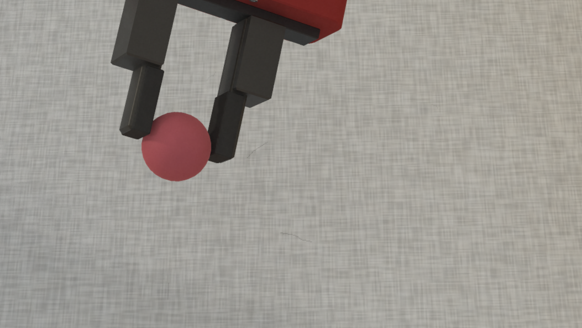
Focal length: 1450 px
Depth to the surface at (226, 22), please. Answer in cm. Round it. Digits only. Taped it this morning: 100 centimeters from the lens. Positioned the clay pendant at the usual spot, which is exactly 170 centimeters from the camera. 100
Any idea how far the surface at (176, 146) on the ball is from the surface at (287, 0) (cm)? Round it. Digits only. 10
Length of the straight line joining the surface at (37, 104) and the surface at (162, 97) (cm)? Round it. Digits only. 8
